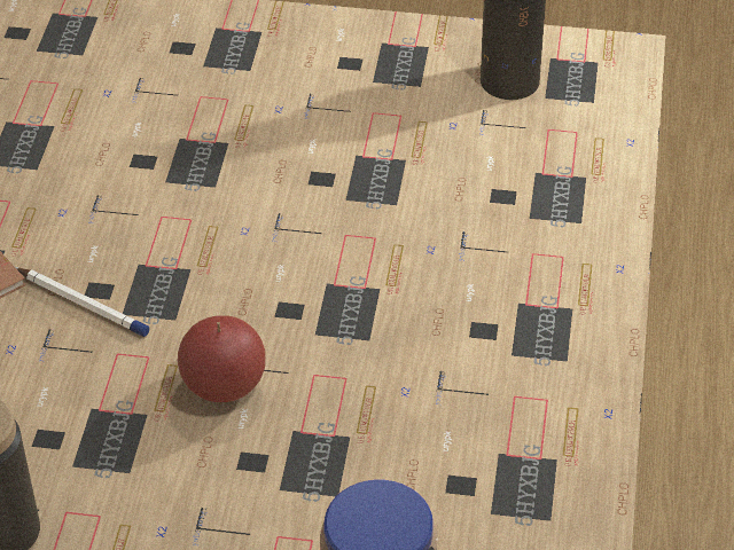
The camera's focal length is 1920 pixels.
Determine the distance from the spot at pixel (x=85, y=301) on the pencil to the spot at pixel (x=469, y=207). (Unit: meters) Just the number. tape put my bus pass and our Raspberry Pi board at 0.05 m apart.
0.37
